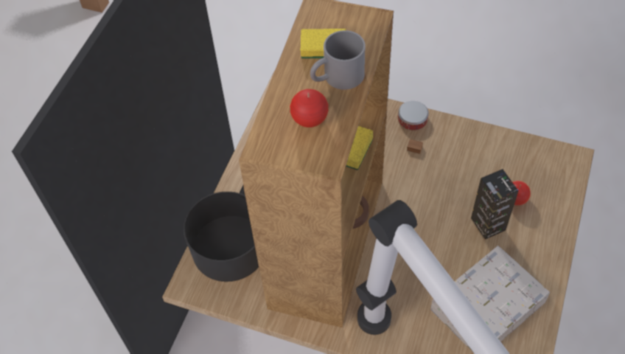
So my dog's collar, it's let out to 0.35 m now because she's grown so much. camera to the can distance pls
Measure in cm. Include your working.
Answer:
True size: about 8.2 cm
Edge pixels: (398, 115), (427, 115)
Size in the image = 427 - 398 = 29 px
Focal length: about 820 px
Depth = focal length * true size / size in the image = 820 * 8.2 / 29 = 231.9 cm
